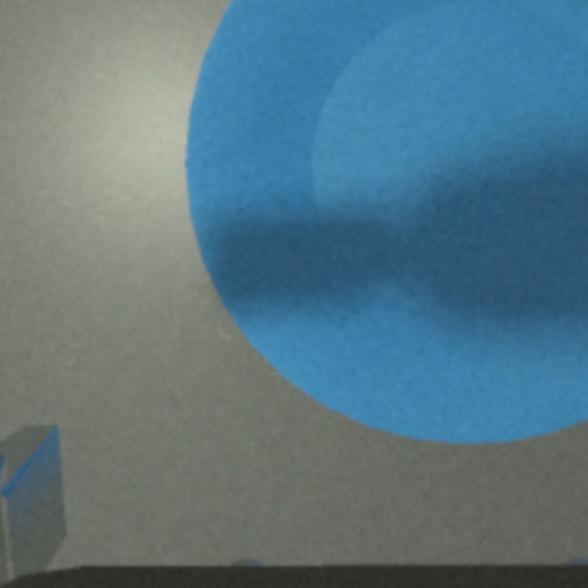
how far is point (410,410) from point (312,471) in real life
5.8 cm

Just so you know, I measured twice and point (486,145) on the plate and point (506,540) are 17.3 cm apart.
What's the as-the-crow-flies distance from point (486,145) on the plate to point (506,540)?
17.3 cm

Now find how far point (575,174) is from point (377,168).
7.5 cm

